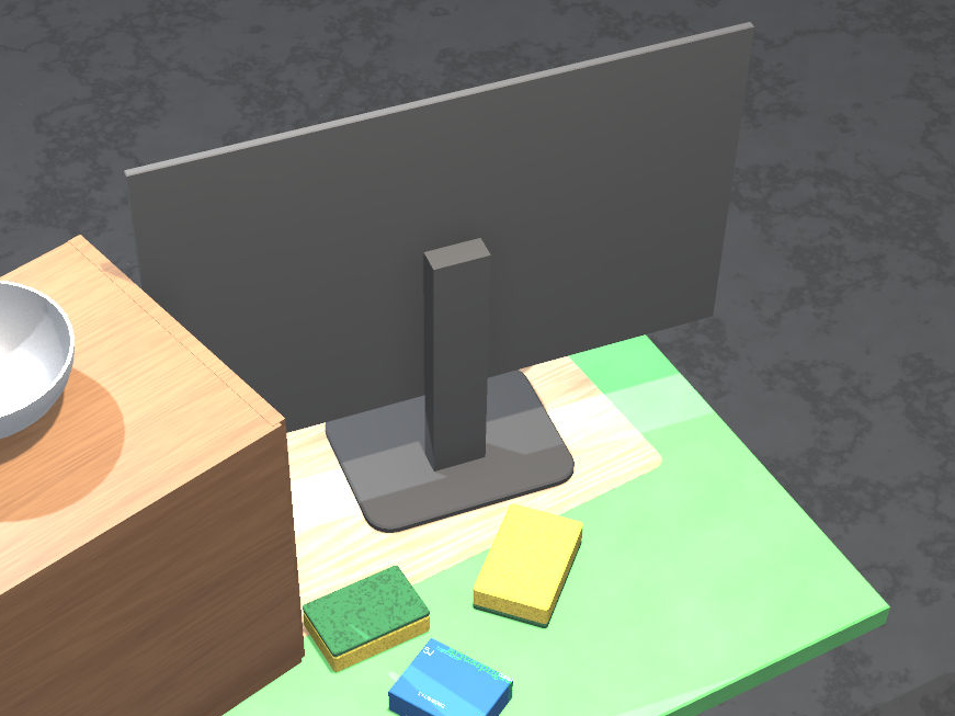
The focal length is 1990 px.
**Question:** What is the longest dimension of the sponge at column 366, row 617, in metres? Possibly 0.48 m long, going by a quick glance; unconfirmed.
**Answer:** I make the sponge at column 366, row 617 about 0.11 meters.

